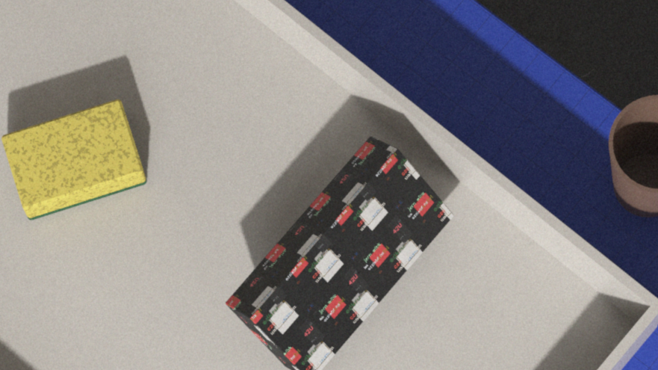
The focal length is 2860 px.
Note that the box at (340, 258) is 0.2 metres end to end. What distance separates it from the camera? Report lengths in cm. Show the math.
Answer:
Real size ≈ 20.0 cm, as given
Opposite edges: (265, 345), (416, 171)
Apparent size = √((416 − 265)² + (345 − 171)²) = 230 px
Depth = focal length × real size / apparent size = 2860 × 20.0 / 230 = 248.7 cm
